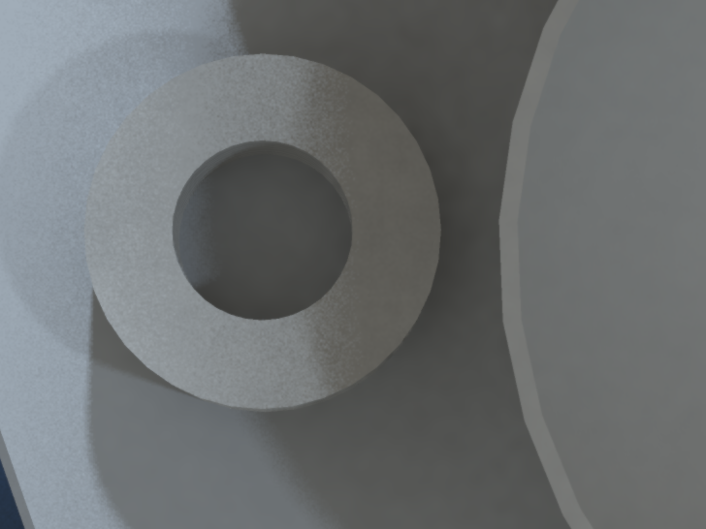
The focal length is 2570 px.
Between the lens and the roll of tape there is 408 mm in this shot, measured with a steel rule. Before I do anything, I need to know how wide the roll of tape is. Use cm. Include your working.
Depth = 40.8 cm (as stated)
Opposite edges: (103, 152), (421, 310)
Size in pixels = sqrt((421 - 103)^2 + (310 - 152)^2) = 355 px
True size = depth * size in pixels / focal length = 40.8 * 355 / 2570 = 5.6 cm
